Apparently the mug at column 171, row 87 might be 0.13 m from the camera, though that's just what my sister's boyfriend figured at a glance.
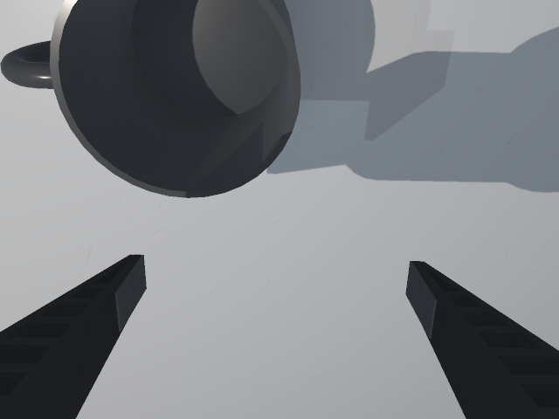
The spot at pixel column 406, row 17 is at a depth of 0.24 m.
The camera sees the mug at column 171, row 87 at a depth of 0.25 m.
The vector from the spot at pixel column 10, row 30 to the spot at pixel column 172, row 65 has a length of 0.09 m.
